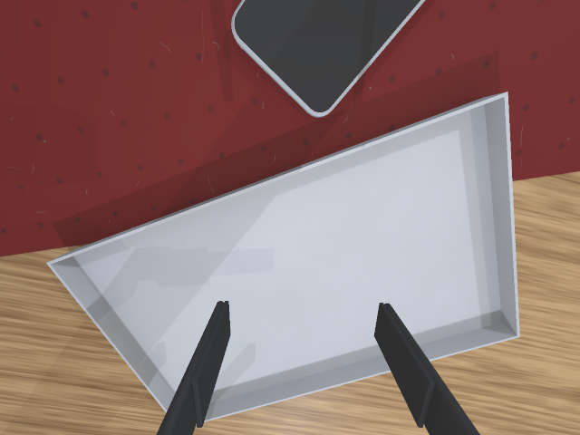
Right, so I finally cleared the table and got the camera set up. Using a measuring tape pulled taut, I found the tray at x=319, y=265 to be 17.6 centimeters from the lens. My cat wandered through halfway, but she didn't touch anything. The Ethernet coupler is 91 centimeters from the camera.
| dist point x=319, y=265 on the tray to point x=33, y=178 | 21.4 centimeters |
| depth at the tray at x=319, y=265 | 17.6 centimeters |
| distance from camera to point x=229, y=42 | 13.2 centimeters |
